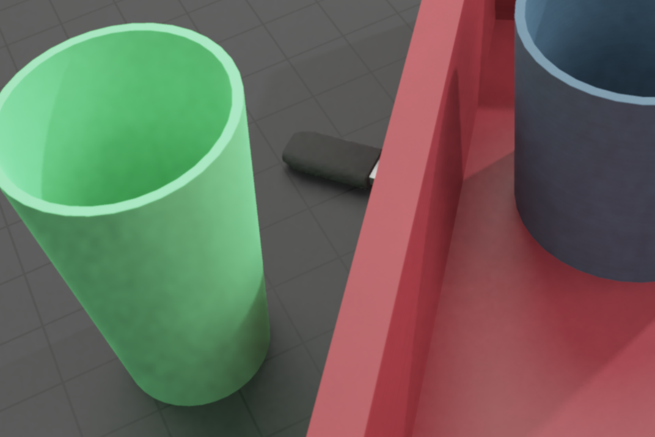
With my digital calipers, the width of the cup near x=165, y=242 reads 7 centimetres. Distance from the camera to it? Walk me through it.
Physical size = 7.0 cm (your figure)
Edges: (61, 276), (249, 145)
Size in the image = √((249 − 61)² + (276 − 145)²) = 229 px
Focal length ≈ 1130 px
Depth = focal length × physical size ÷ size in the image = 1130 × 7.0 ÷ 229 = 34.5 cm
